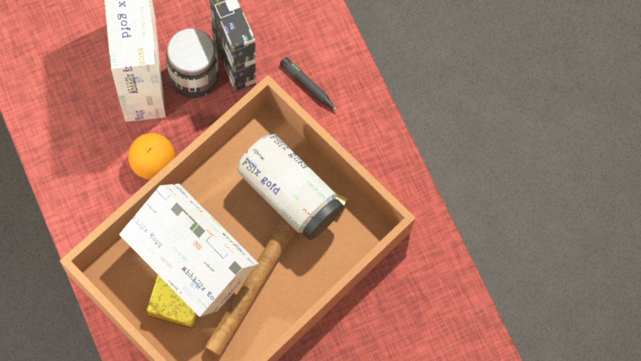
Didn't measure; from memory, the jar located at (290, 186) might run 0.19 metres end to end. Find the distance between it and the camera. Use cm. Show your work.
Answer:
Physical size ≈ 15.6 cm
Opposite edges: (250, 147), (329, 225)
Size in pixels = √((329 - 250)² + (225 - 147)²) = 111 px
Focal length ≈ 1410 px
Distance from the camera = focal length · physical size / size in pixels = 1410 · 15.6 / 111 = 198.2 cm
